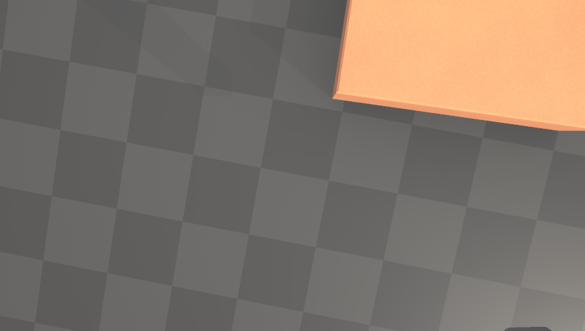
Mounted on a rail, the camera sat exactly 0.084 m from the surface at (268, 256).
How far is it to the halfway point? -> Going by the figure you gave, it's 0.042 m.
